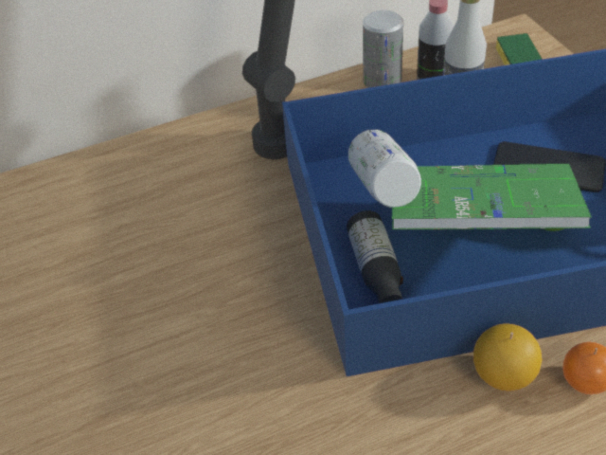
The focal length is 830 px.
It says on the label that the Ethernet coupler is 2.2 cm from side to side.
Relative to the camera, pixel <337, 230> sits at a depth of 117 cm.
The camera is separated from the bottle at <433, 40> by 132.1 cm.
